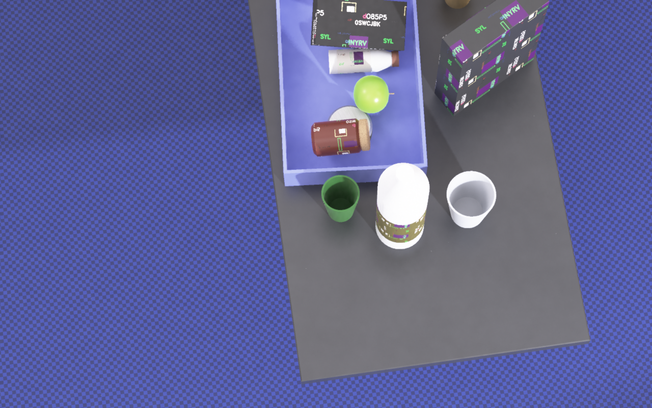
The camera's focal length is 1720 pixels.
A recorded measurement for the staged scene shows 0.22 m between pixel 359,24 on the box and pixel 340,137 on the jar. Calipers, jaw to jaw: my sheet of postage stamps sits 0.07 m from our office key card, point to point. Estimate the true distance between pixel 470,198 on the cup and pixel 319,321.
It comes to 0.36 m.

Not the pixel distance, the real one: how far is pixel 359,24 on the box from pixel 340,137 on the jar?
According to the information above, 0.22 m.

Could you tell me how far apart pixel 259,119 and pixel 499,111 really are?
It comes to 0.79 m.

